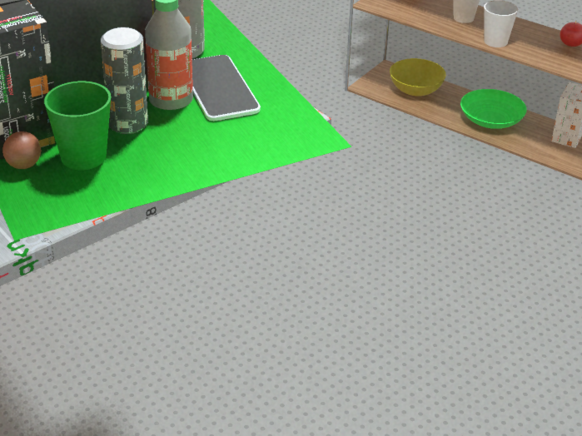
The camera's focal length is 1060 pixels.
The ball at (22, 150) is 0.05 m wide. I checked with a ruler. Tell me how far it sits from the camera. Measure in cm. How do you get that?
True size ≈ 5.0 cm (your figure)
Opposite edges: (2, 150), (40, 150)
Apparent size = 40 − 2 = 38 px
Distance = focal length × true size / apparent size = 1060 × 5.0 / 38 = 139.5 cm
